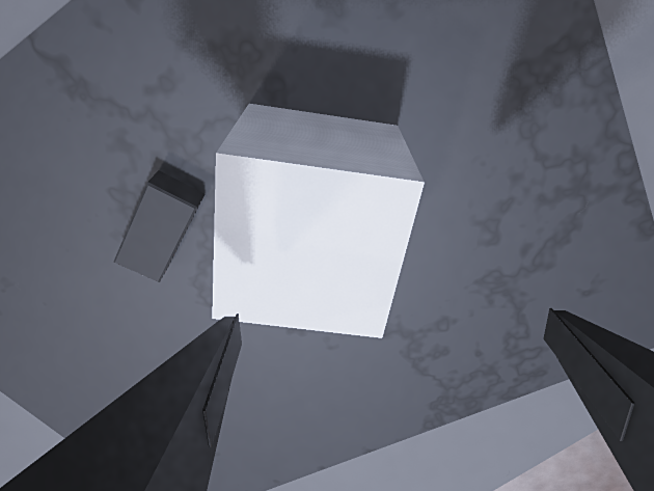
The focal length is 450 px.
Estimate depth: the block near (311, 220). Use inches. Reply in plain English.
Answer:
Close to 5 in.
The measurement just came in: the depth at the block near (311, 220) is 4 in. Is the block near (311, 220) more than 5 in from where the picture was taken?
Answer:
Nope.
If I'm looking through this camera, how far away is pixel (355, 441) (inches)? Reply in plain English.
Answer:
That's 8 in.
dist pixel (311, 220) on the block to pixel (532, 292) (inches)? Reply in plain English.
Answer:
Straight line: 4 in.
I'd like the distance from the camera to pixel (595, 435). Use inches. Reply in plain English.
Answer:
The camera is 43 in from pixel (595, 435).
